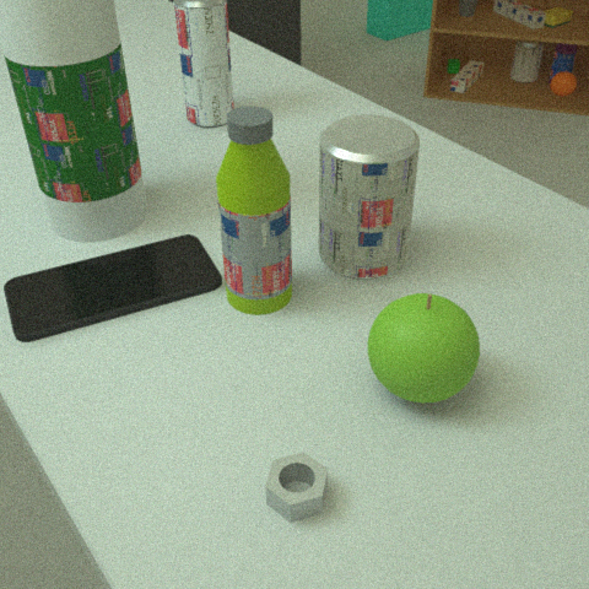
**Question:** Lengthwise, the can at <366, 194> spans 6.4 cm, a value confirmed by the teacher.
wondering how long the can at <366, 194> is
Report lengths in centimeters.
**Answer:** 6.4 cm

